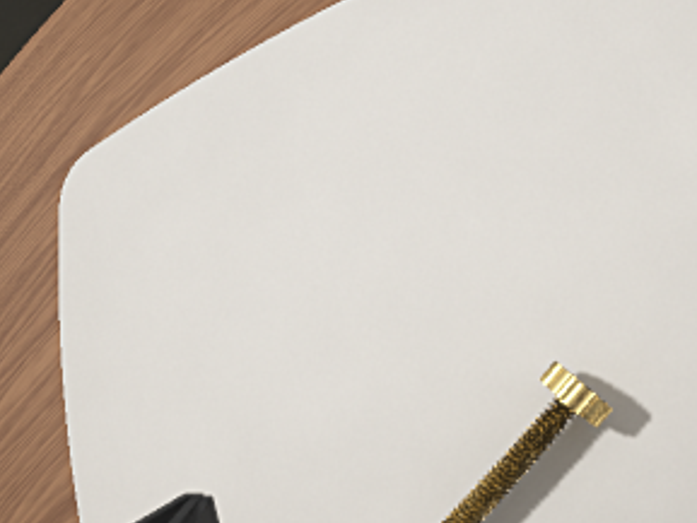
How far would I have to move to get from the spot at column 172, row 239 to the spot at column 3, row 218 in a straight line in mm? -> 108 mm
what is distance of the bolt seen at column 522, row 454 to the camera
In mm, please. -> 111 mm
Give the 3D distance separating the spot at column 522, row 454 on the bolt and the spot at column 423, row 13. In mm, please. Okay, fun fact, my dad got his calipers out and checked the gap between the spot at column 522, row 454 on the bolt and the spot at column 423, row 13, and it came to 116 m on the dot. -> That 116 m doesn't fit this picture. I'd estimate 116 mm.
